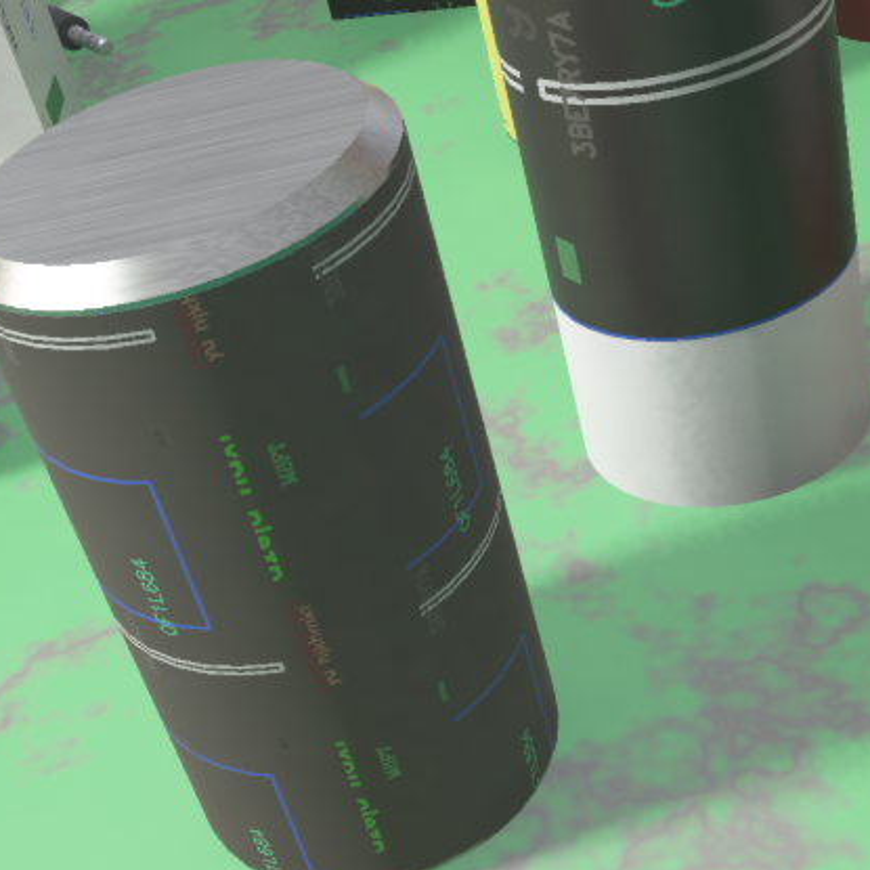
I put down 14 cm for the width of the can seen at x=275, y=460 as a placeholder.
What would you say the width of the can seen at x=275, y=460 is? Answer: 6.3 cm
